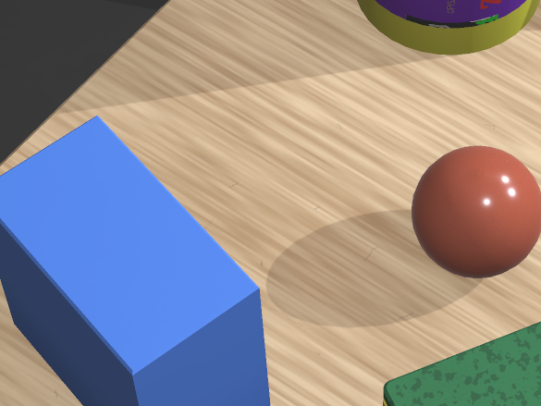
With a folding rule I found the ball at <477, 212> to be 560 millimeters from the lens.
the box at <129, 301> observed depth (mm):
506
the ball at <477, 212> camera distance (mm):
560
